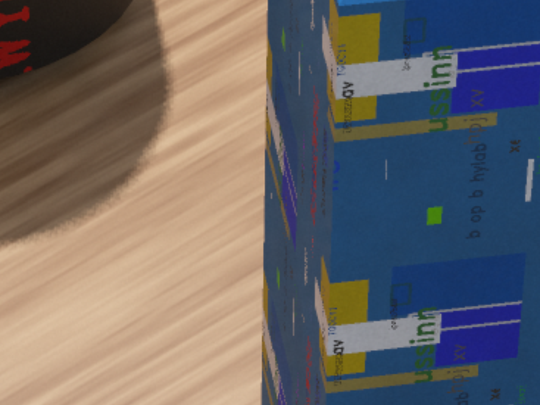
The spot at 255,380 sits 803 mm from the camera.
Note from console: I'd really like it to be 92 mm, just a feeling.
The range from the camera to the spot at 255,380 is 803 mm.
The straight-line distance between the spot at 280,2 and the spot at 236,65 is 212 mm.
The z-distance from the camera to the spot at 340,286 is 641 mm.
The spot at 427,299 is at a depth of 647 mm.
